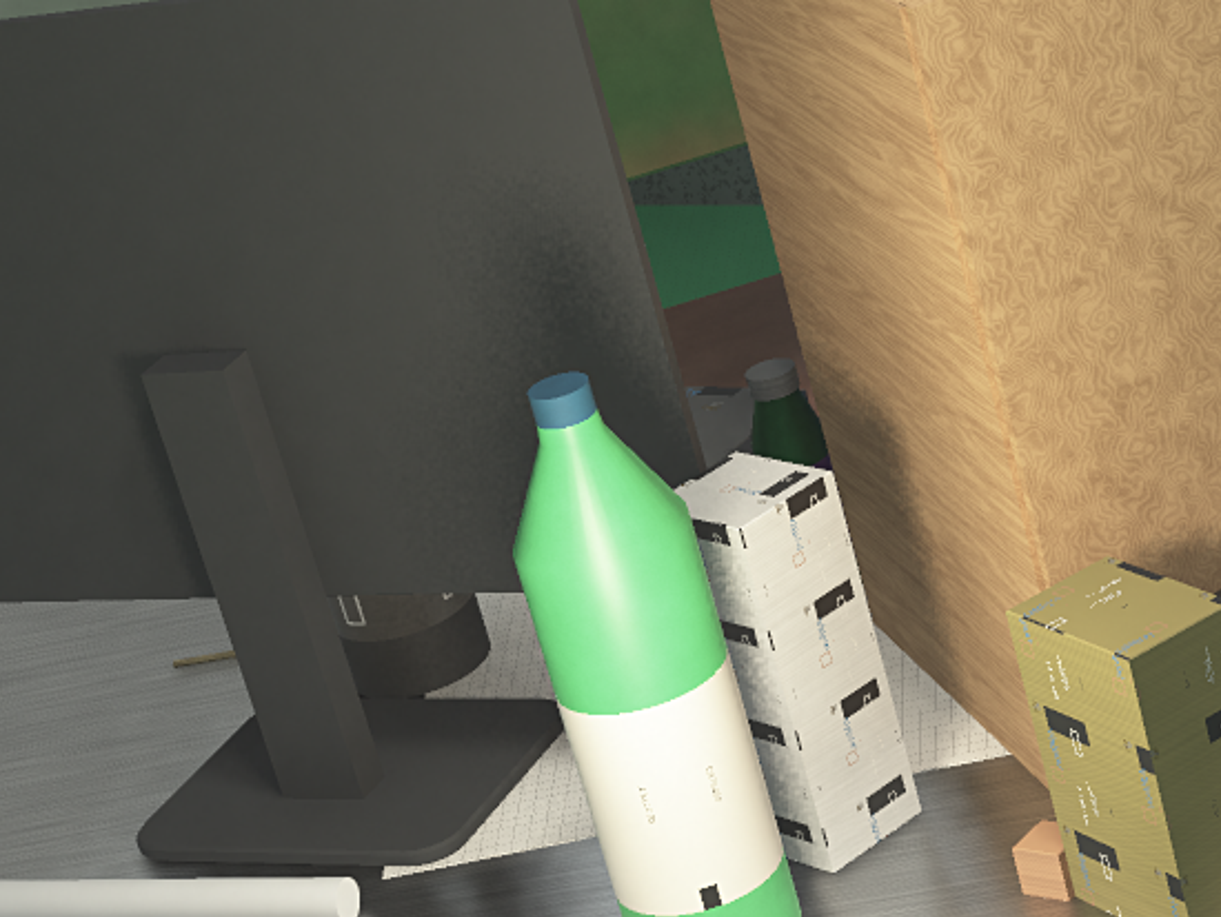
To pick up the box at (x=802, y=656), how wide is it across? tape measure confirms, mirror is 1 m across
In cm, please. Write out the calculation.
Distance from the camera ≈ 195.8 cm
Edge pixels: (738, 676), (872, 636)
Span in the image = √((872 − 738)² + (676 − 636)²) = 140 px
Focal length ≈ 3840 px
Real span = distance from the camera × span in the image / focal length = 195.8 × 140 / 3840 = 7.1 cm
